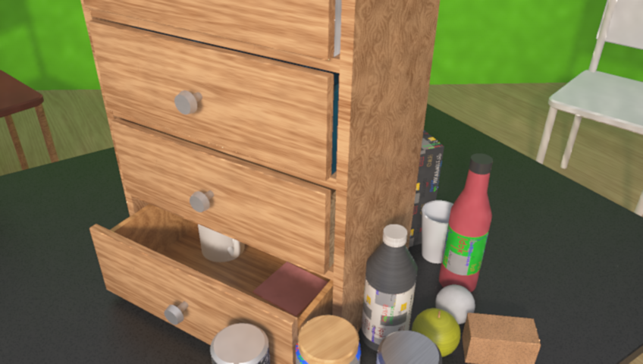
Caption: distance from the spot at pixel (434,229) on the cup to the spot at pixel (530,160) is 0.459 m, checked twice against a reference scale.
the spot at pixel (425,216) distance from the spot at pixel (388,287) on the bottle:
0.218 m.
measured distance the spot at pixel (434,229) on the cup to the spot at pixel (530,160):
0.459 m.
